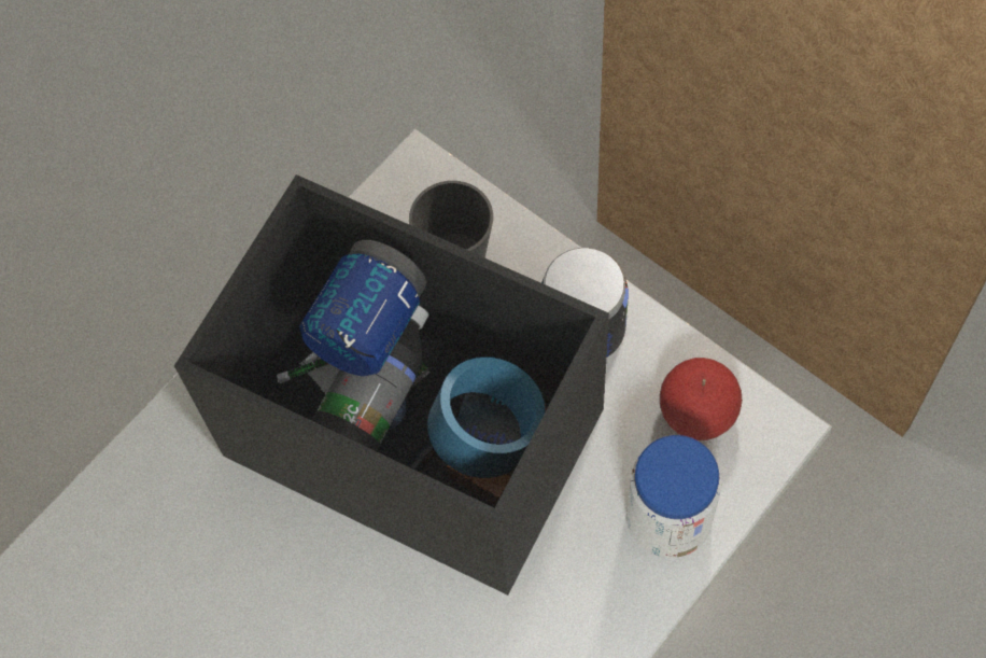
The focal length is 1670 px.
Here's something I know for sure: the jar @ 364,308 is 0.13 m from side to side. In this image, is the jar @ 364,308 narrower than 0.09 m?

no

